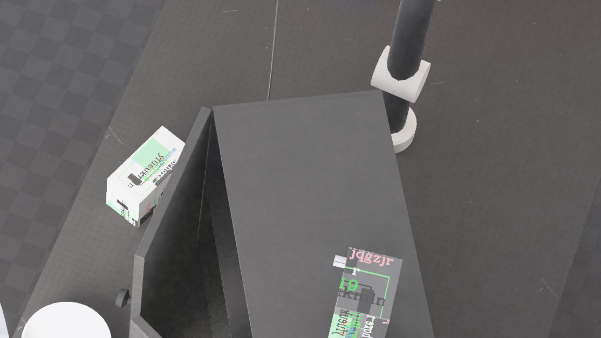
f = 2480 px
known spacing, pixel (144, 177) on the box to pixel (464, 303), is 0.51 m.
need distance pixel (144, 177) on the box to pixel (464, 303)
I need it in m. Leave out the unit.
0.51

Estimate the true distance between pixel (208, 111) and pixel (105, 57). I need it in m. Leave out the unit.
1.53

